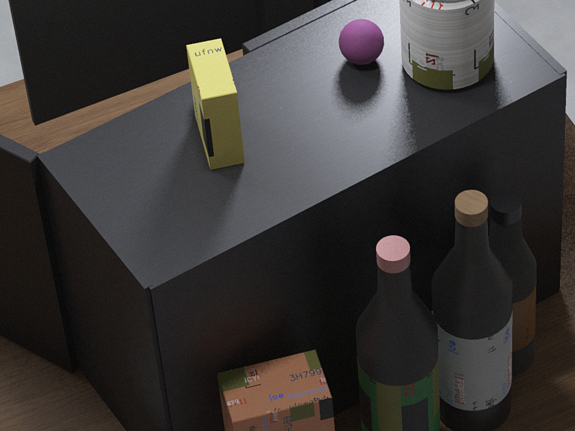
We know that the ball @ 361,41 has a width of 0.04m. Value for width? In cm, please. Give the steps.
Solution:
Real span ≈ 4.0 cm (given)
So the width is 4.0 cm.
